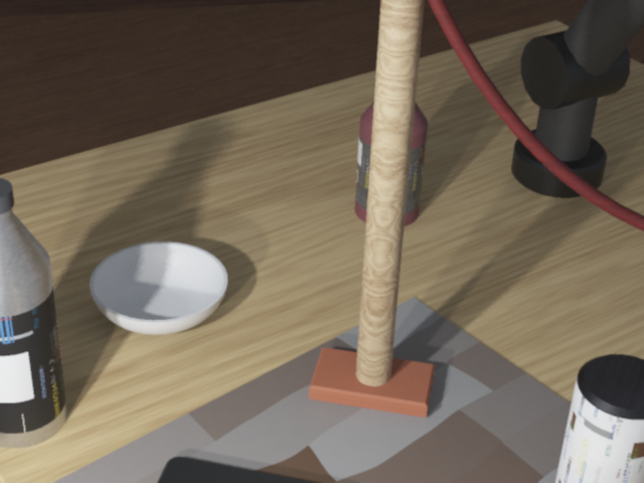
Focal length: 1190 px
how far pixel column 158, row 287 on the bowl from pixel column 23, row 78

About 1829 mm.

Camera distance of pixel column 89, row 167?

About 1252 mm.

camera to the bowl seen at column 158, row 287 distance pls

About 1076 mm.

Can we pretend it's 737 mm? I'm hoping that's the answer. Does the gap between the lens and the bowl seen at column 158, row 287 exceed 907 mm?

Yes.

